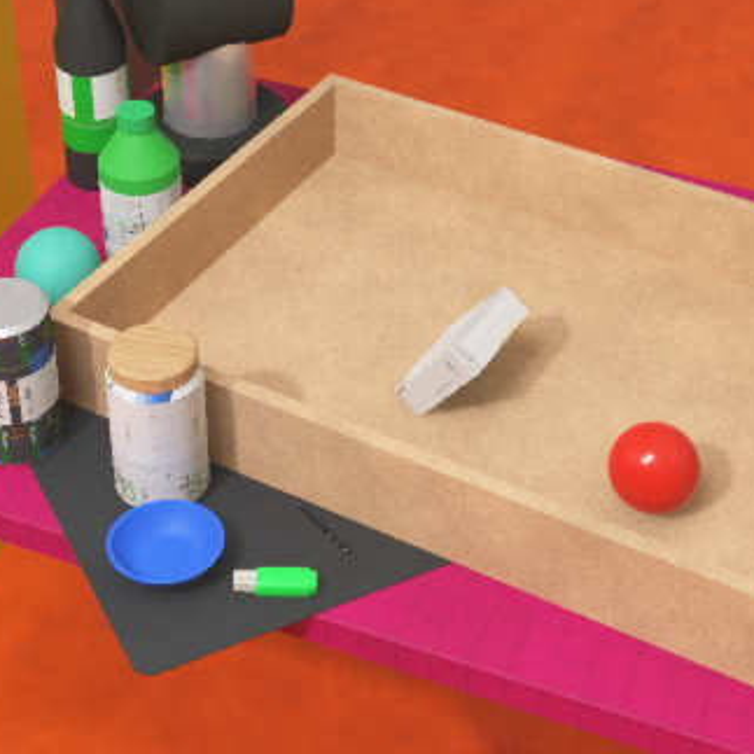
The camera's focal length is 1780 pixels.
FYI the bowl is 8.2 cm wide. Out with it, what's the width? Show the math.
Actual size ≈ 8.2 cm (as stated)
There's nothing to calculate: the width is 8.2 cm.
